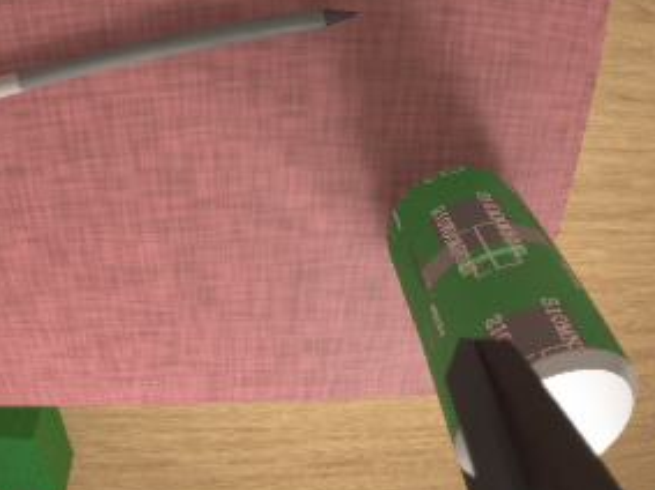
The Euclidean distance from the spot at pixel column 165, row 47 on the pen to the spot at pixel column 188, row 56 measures 1.3 cm.
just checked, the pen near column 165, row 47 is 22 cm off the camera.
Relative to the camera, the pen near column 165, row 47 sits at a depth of 22 cm.
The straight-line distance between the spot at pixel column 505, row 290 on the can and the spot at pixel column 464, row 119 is 9.1 cm.
